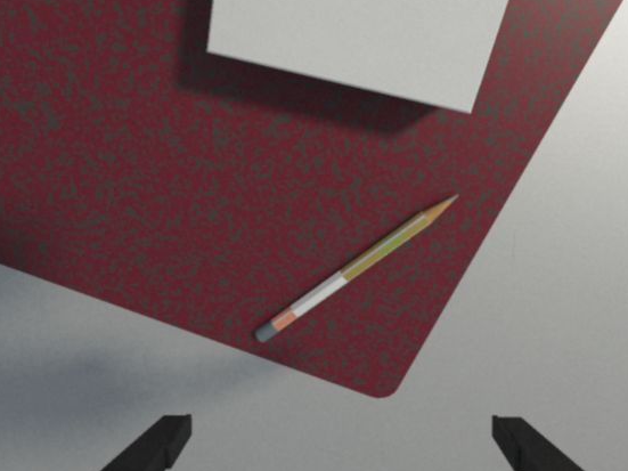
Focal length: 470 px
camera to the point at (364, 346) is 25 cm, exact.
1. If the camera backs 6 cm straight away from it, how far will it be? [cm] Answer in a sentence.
That comes to 31 cm.
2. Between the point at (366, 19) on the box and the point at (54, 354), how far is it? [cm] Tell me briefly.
Straight line: 24.1 cm.
